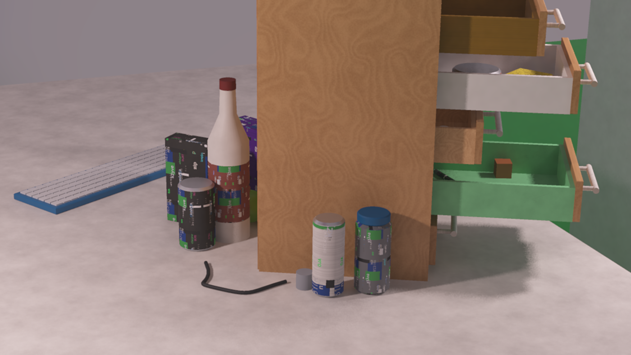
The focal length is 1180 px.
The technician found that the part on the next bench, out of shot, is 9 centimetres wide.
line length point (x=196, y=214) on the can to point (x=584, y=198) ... 251 centimetres
